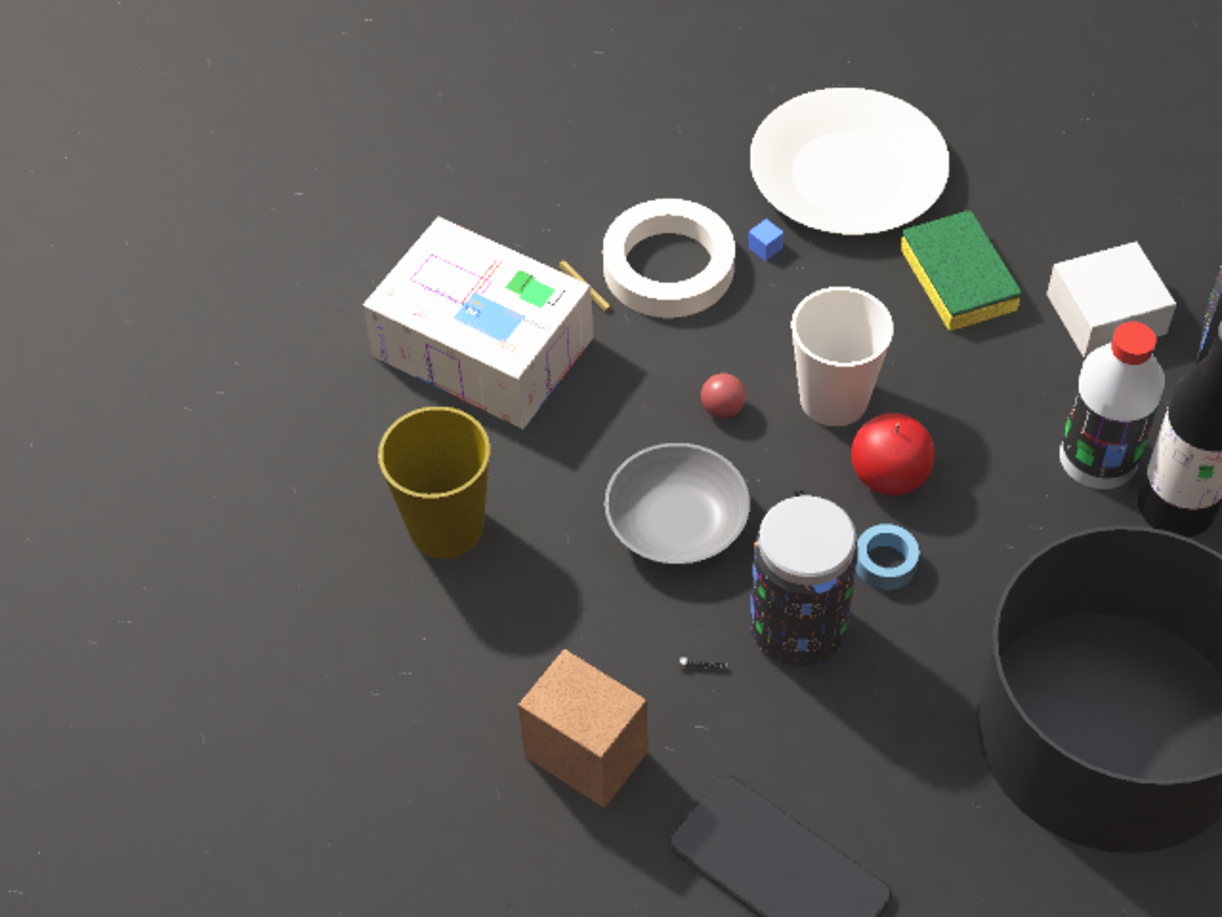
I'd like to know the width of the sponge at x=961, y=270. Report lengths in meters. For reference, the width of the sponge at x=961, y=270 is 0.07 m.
0.07 m
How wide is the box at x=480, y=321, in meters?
0.17 m
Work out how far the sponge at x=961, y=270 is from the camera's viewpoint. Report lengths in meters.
The camera is 1.72 m from the sponge at x=961, y=270.
